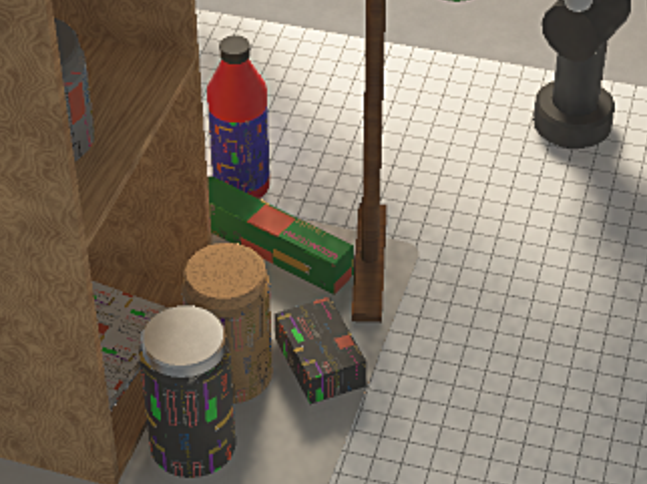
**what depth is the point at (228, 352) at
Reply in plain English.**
The point at (228, 352) has a depth from the camera of 1.48 metres.

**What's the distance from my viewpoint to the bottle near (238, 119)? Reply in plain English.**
The z-distance from the camera to the bottle near (238, 119) is 1.72 metres.

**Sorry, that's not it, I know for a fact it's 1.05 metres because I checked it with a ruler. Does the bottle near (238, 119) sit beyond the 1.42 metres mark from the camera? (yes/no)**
No.

